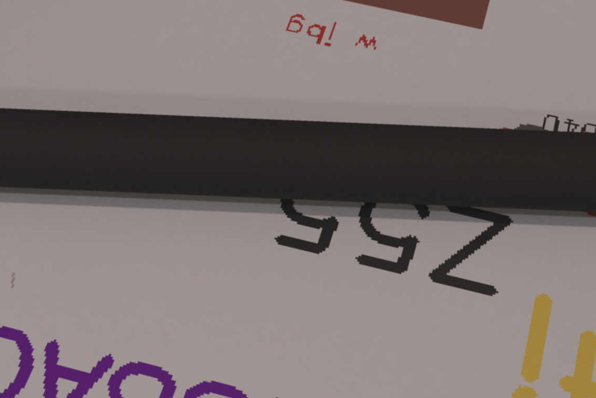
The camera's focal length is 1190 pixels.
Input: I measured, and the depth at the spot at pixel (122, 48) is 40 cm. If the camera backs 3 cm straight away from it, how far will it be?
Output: 43 cm
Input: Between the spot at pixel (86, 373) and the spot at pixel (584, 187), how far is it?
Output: 15.2 cm
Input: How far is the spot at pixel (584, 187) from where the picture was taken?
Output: 34.6 cm
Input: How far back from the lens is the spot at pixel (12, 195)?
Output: 36.5 cm
